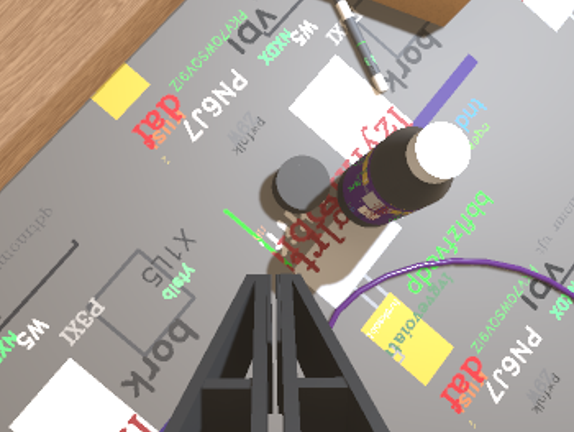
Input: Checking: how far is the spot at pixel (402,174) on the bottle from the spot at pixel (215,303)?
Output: 14.8 cm
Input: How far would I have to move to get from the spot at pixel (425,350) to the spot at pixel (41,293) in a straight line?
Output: 25.4 cm
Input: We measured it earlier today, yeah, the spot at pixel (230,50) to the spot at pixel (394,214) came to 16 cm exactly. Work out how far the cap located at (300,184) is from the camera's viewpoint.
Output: 43.2 cm
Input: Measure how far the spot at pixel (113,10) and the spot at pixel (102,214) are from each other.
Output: 81.8 cm
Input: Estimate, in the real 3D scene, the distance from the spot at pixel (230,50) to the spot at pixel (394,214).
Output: 16 cm
